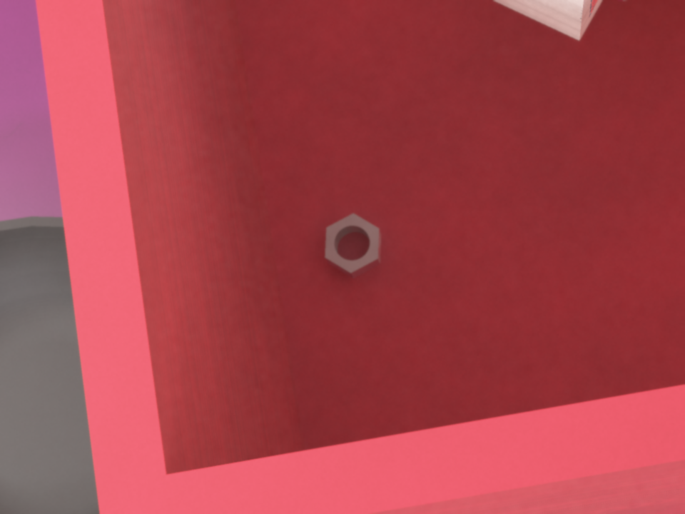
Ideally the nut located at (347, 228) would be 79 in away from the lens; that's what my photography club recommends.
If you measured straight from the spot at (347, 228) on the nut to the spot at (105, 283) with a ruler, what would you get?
approx. 8.7 in
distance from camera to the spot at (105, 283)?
approx. 10.8 in
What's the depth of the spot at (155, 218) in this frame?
approx. 11.8 in
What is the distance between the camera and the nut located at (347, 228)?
approx. 19.3 in
